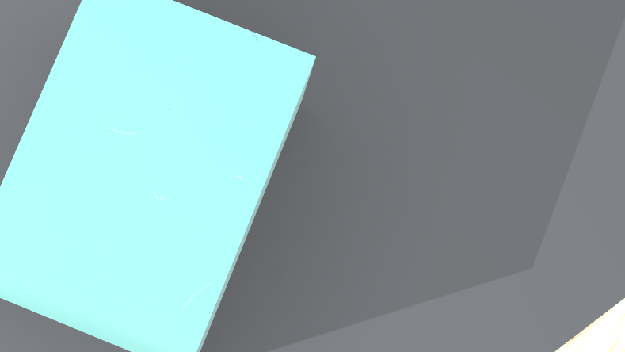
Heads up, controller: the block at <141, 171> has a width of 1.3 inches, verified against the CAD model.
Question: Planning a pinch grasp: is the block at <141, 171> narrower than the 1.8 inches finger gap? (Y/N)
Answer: Y

